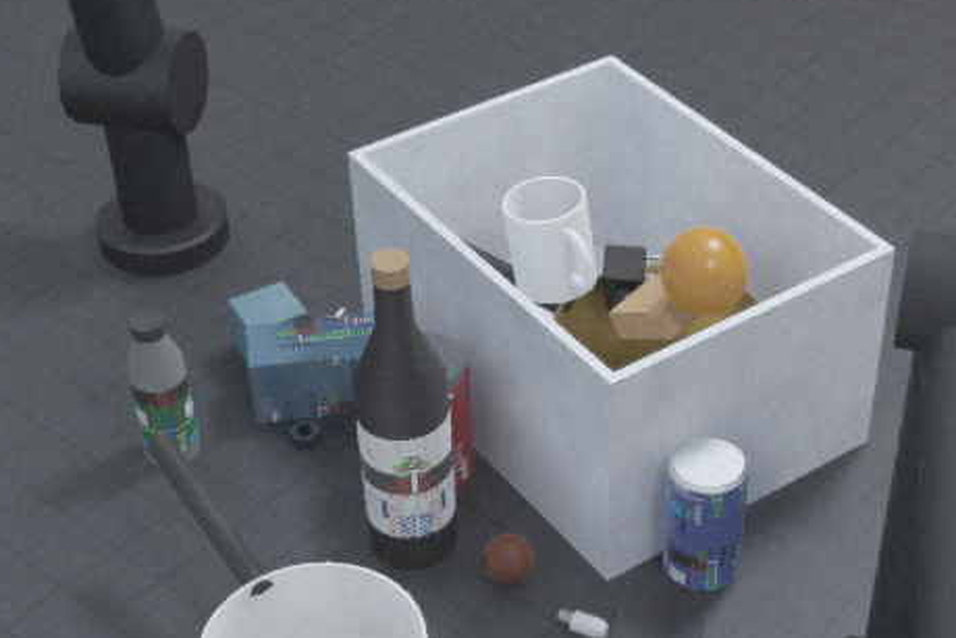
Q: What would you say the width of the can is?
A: 0.06 m
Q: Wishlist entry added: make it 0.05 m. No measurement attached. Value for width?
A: 0.06 m
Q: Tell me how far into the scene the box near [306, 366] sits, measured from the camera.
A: 1.59 m
